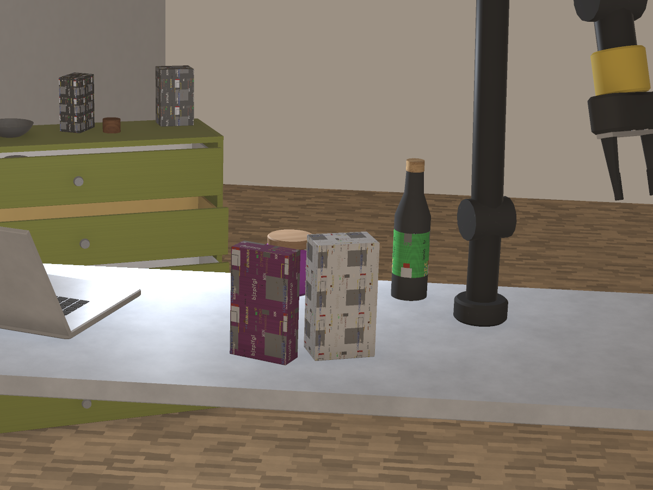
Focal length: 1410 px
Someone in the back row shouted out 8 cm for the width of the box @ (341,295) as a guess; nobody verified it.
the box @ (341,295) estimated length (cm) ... 18
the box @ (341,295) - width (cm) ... 10
